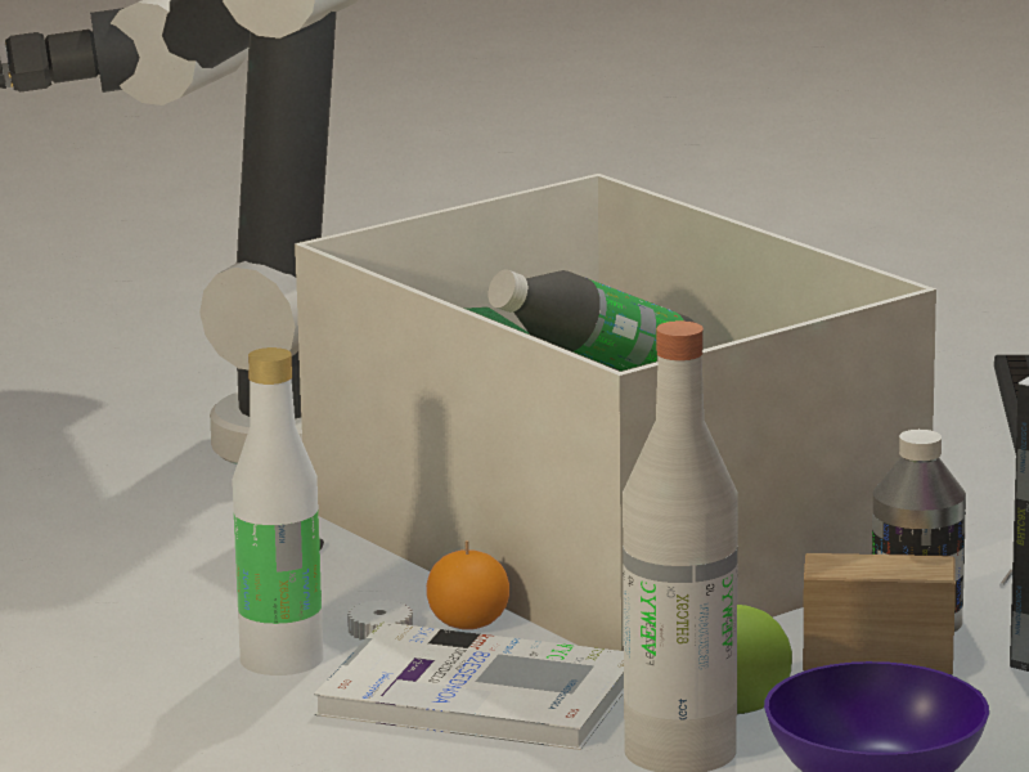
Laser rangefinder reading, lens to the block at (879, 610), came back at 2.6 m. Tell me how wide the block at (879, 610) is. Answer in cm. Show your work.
Depth ≈ 260.0 cm (your figure)
Endpoints: (804, 611), (953, 615)
Size in pixels = sqrt((953 - 804)^2 + (615 - 611)^2) = 149 px
Focal length ≈ 3730 px
Physical size = depth * size in pixels / focal length = 260.0 * 149 / 3730 = 10.4 cm
